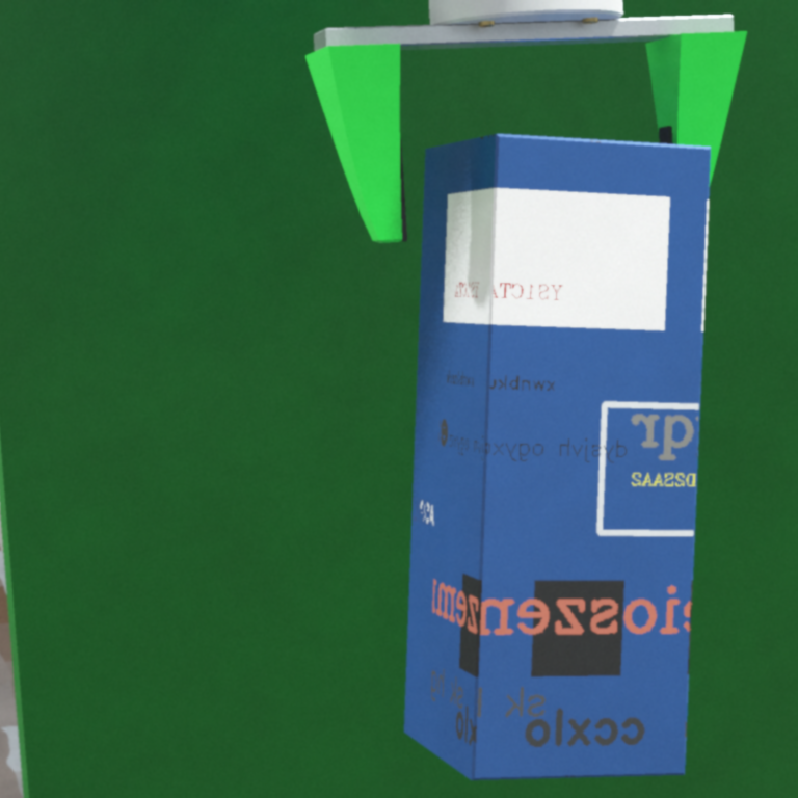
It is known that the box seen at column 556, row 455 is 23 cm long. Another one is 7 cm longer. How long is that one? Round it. 30 cm
